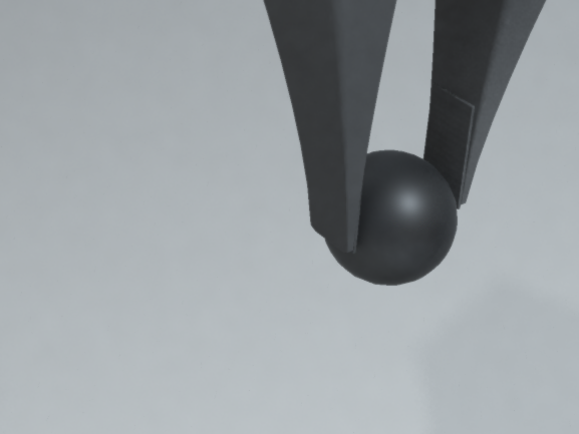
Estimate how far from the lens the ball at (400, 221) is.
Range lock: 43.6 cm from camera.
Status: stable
43.6 cm.

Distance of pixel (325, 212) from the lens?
43.7 cm.

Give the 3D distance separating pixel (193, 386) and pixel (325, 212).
159.8 cm.

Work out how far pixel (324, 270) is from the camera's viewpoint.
227.9 cm.

